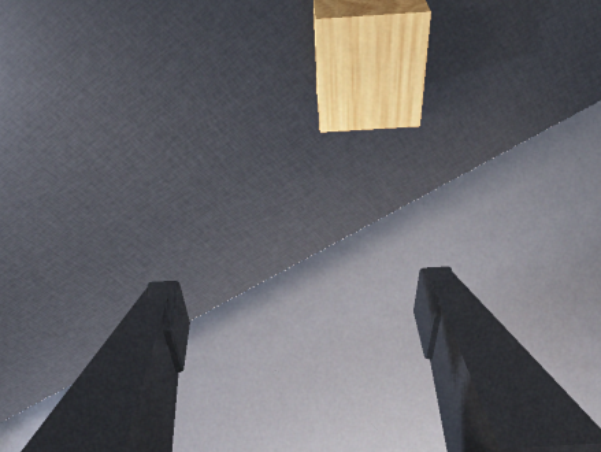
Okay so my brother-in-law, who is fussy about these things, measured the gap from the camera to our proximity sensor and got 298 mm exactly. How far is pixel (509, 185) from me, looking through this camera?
About 524 mm.

